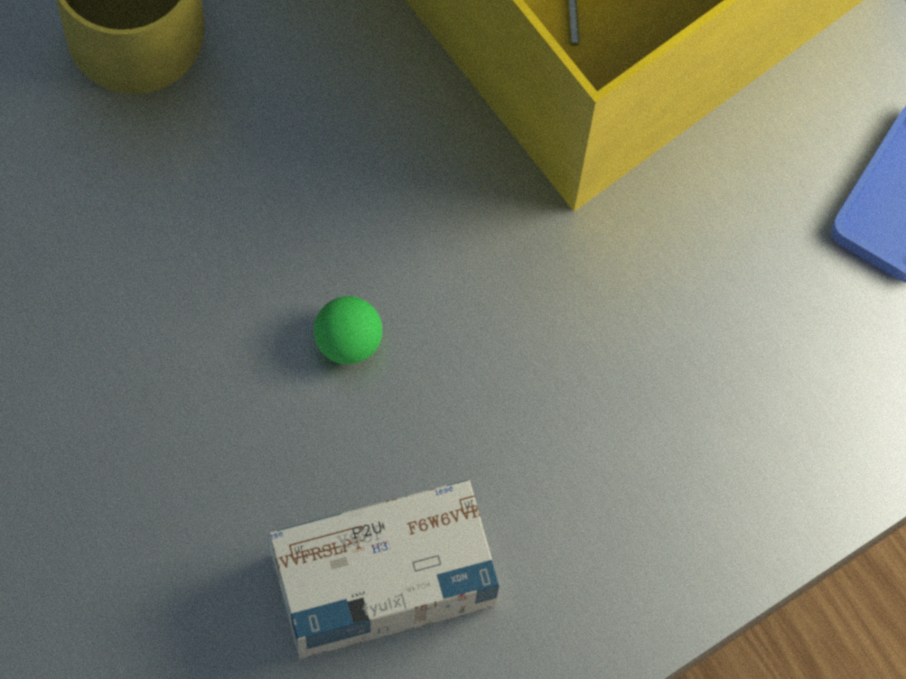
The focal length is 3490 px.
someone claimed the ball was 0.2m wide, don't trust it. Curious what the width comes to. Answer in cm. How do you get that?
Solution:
Distance from the camera ≈ 216.6 cm
Edges: (313, 330), (381, 330)
Size in the image = 381 − 313 = 68 px
Physical size = distance from the camera × size in the image ÷ focal length = 216.6 × 68 ÷ 3490 = 4.2 cm
